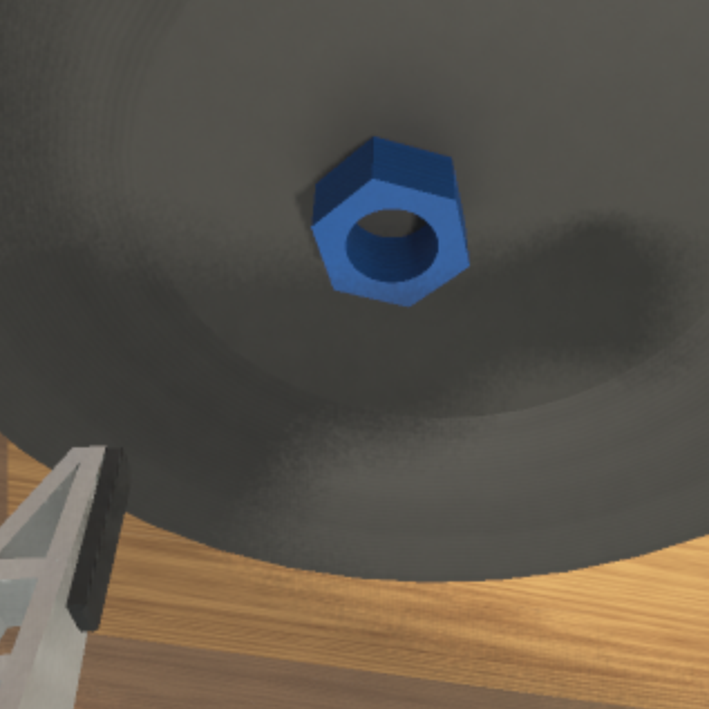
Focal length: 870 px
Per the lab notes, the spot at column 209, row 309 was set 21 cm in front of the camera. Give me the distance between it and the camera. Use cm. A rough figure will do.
Using the given value, 21 cm.

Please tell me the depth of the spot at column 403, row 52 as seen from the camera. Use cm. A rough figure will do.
16 cm from the camera.

